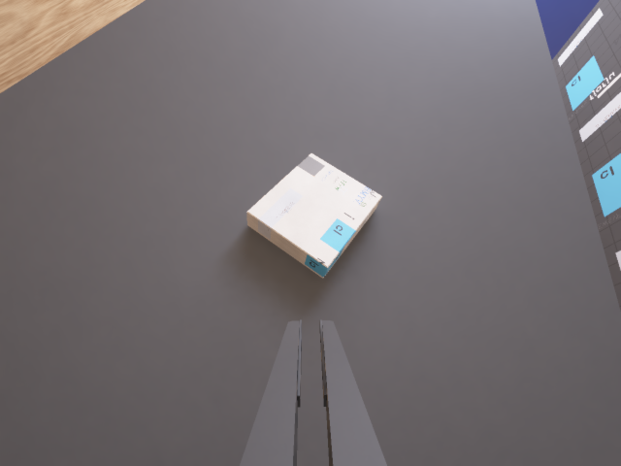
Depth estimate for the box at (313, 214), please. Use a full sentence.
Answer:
The camera sees the box at (313, 214) at a depth of 28.3 cm.
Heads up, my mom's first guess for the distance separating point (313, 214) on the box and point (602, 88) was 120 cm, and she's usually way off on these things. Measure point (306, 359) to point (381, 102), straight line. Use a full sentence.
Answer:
The distance from point (306, 359) to point (381, 102) is 35 cm.
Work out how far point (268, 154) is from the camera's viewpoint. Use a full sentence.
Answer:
The camera sees point (268, 154) at a depth of 34.5 cm.
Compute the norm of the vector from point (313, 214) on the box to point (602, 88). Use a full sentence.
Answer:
Measured in 3D, the distance from point (313, 214) on the box to point (602, 88) is 85.6 cm.
